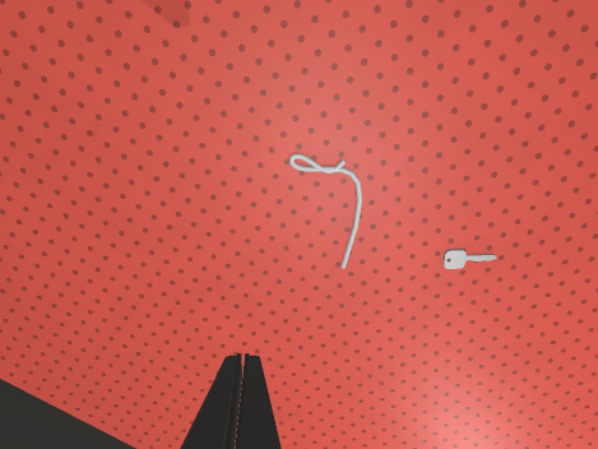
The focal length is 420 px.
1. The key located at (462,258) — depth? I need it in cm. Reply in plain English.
The camera sees the key located at (462,258) at a depth of 40.6 cm.
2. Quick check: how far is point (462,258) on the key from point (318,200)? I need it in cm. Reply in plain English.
The 3D distance between point (462,258) on the key and point (318,200) comes to 14.8 cm.
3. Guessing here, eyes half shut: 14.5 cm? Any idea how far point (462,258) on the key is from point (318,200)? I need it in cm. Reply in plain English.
The straight-line distance between point (462,258) on the key and point (318,200) is 14.8 cm.
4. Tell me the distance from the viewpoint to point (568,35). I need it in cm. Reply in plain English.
The range from the camera to point (568,35) is 34 cm.
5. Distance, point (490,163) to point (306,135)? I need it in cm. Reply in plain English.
The 3D distance between point (490,163) and point (306,135) comes to 16.1 cm.
